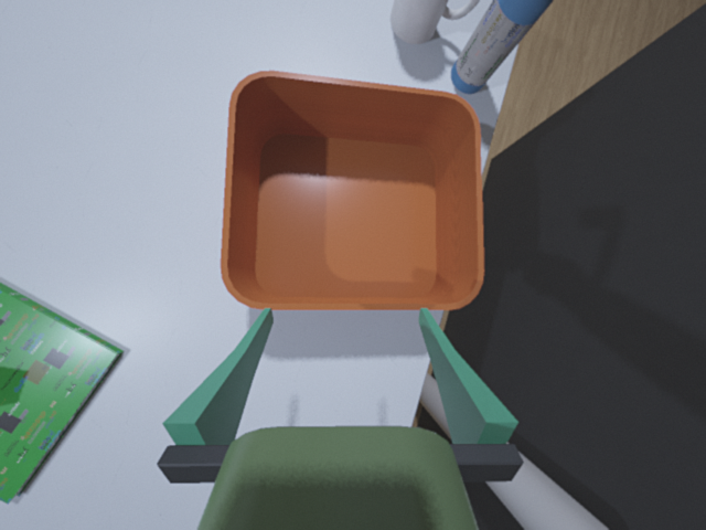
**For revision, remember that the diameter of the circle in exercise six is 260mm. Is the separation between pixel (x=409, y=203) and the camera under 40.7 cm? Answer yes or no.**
yes

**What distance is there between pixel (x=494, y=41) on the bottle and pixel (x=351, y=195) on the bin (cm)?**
23.5 cm

